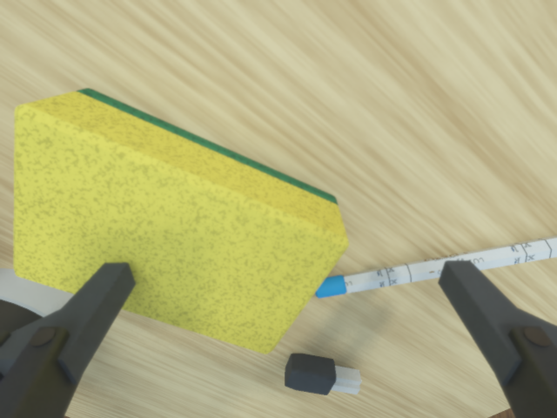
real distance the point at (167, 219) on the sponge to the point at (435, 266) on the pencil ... 105 mm
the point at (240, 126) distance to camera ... 103 mm
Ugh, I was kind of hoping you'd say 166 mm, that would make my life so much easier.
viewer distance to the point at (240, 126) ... 103 mm
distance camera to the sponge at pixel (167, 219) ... 86 mm
